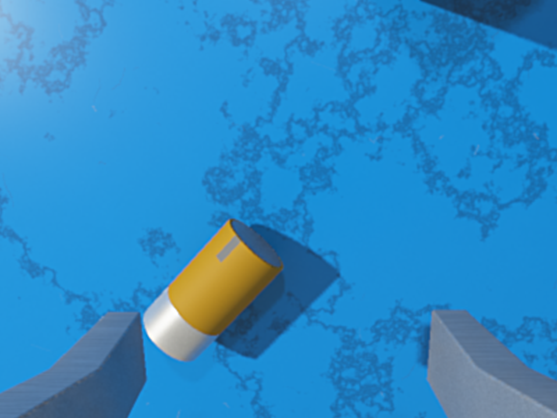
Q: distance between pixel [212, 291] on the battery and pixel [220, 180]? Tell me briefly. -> Estimated: 0.05 meters.
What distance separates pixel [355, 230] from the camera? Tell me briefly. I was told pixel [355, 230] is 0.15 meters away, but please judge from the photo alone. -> Maybe 0.21 meters.
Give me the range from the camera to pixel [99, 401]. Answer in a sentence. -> Pixel [99, 401] sits about 0.09 meters away.
